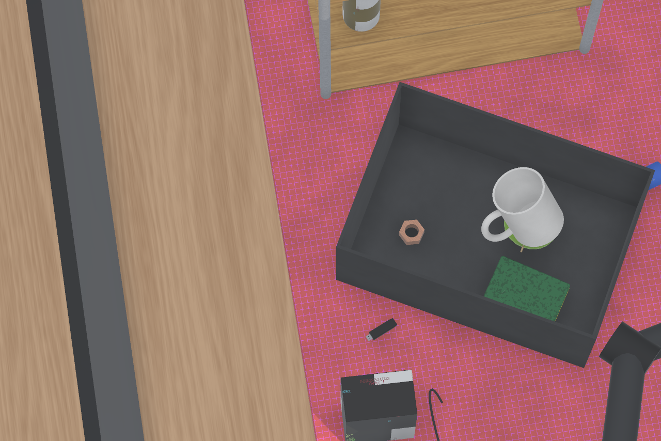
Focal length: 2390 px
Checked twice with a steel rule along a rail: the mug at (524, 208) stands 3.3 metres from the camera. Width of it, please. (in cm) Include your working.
Depth = 330.0 cm, as given
Edges: (493, 202), (561, 211)
Span in pixels = sqrt((561 - 493)**2 + (211 - 202)**2) = 69 px
True span = depth * span in pixels / focal length = 330.0 * 69 / 2390 = 9.5 cm
